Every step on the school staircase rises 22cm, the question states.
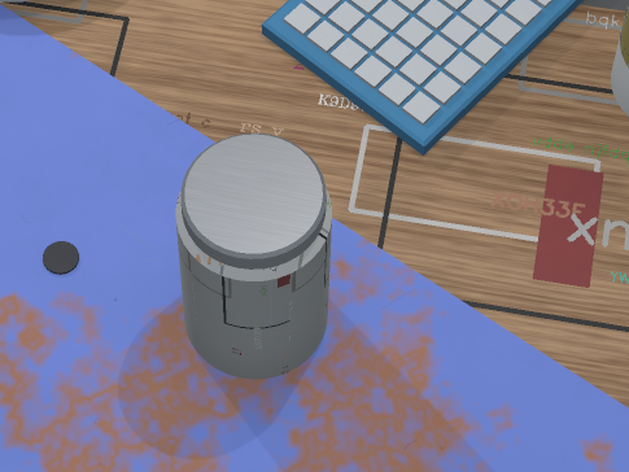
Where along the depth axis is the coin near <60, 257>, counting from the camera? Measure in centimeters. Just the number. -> 123.4
